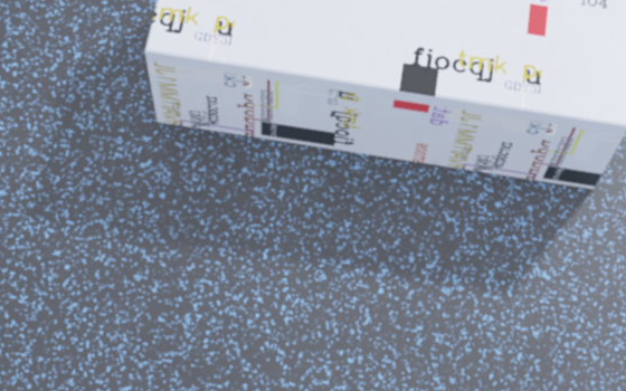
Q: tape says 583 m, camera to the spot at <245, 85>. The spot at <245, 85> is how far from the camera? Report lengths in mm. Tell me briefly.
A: It looks closer to 583 millimeters, so I'd double-check that 583 m.
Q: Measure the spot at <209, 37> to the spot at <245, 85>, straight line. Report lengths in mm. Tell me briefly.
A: It's about 26 millimeters.
